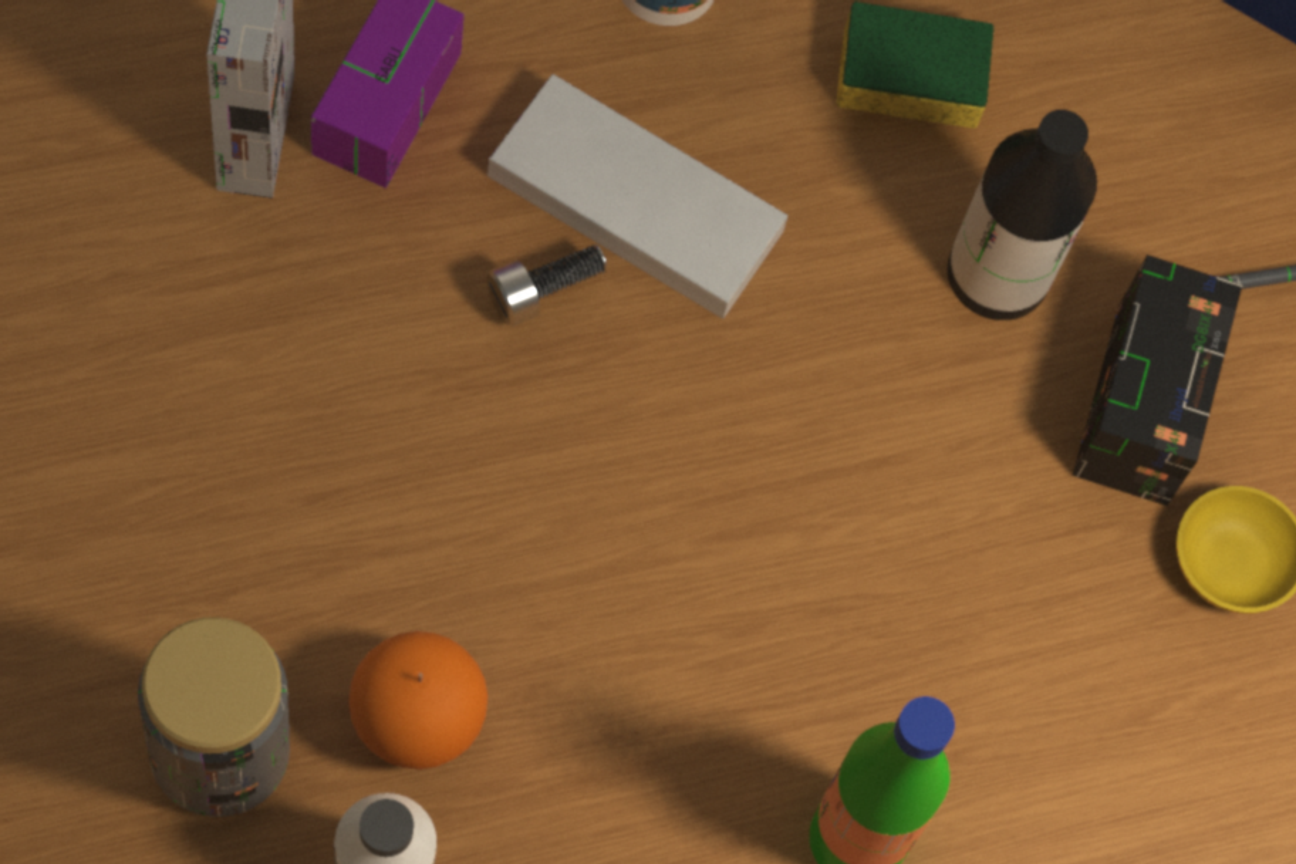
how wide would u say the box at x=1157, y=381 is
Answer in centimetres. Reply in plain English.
About 7 centimetres.
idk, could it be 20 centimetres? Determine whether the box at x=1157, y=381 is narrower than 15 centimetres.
yes
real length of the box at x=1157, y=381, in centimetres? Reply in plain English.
Probably 14 centimetres.
